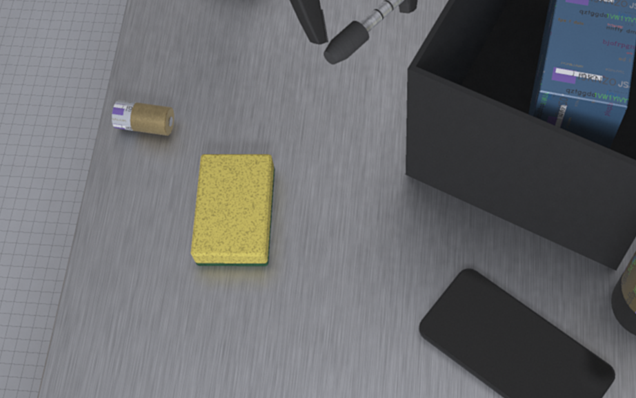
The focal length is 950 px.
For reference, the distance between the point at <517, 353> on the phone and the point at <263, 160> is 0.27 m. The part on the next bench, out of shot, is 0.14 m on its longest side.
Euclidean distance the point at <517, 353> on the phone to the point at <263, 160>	0.27 m.
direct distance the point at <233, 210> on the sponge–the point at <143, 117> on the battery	0.13 m.
